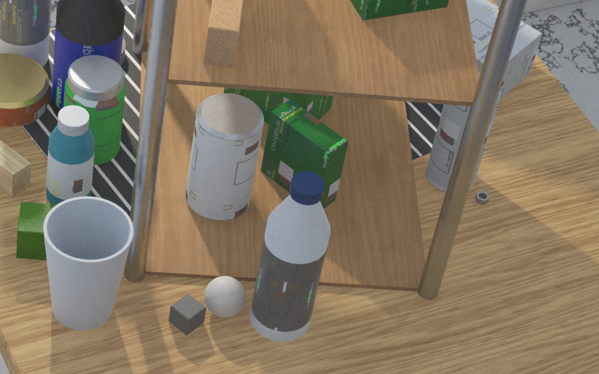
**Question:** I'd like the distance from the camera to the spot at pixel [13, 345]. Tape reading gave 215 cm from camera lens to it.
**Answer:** 215 cm.

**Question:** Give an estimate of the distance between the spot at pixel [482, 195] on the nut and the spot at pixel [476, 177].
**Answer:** 4 cm.

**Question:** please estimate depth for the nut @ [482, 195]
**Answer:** 245 cm.

